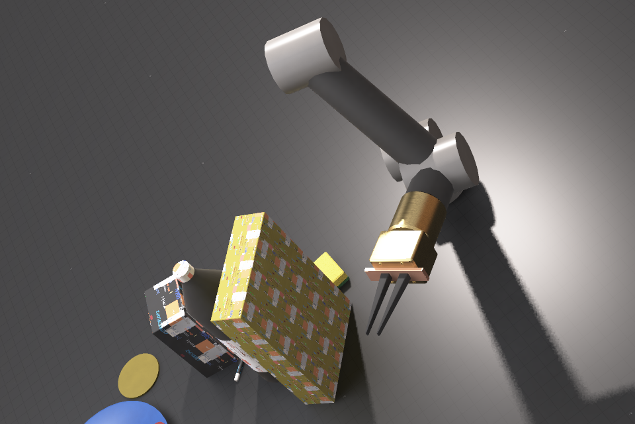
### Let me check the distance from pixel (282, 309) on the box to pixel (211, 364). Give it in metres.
0.3m

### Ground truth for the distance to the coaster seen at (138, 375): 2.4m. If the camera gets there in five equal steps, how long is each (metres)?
0.48m

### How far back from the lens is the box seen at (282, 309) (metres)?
2.05m

